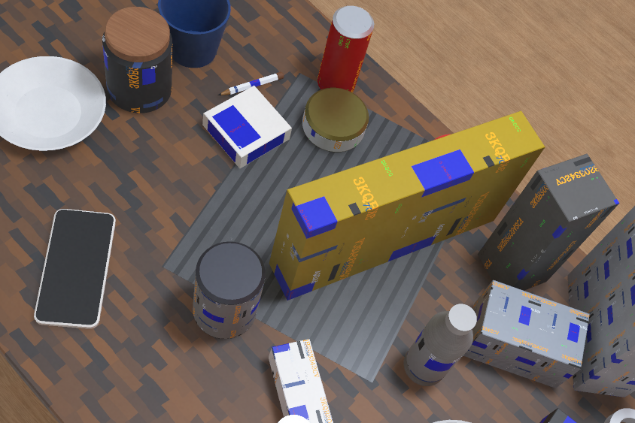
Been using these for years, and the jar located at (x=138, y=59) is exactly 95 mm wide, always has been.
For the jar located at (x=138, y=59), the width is 95 mm.
